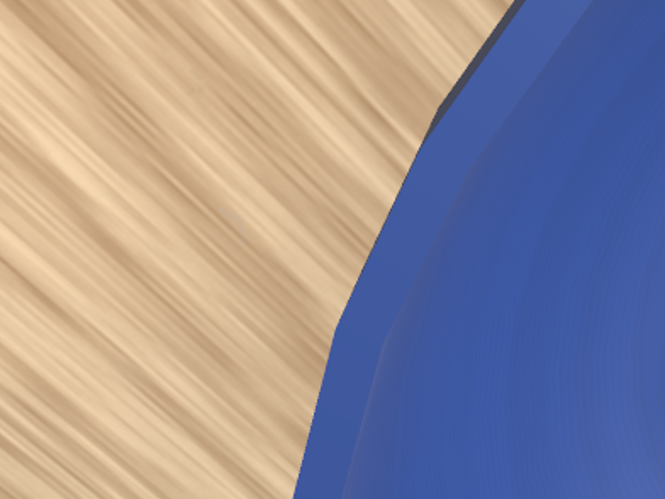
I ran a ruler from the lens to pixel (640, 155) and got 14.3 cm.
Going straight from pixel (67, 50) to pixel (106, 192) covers 1.9 cm.
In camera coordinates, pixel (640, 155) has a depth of 14.3 cm.
